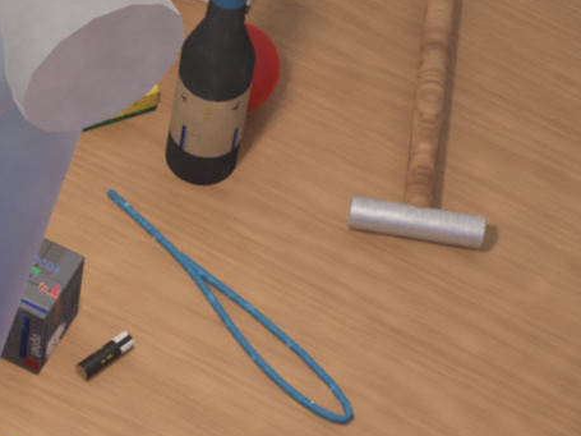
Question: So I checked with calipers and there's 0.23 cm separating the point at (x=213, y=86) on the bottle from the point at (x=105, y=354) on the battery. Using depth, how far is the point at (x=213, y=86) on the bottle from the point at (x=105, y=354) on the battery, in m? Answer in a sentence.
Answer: 0.23 cm can't be right. It looks like about 0.23 meters.

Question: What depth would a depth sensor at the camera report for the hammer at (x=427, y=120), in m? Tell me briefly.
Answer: 2.65 meters.

